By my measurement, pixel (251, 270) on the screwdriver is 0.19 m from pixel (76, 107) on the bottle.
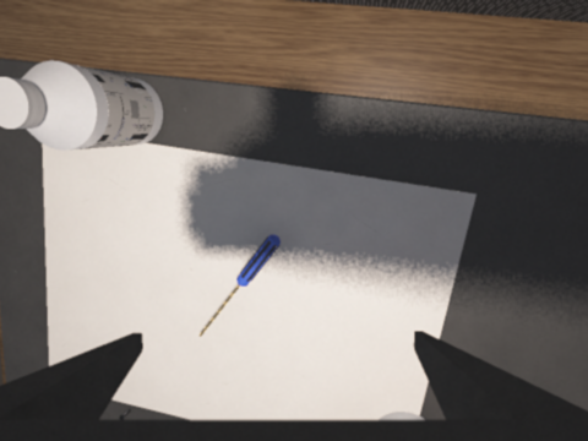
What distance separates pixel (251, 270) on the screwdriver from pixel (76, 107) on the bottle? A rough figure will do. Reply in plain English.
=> I get 0.19 m.
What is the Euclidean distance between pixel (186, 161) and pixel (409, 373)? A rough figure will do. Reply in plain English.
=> It comes to 0.29 m.
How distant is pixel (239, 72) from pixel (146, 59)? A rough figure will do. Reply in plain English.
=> 0.32 m
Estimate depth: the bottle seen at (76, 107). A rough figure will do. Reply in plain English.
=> It's 0.26 m away.
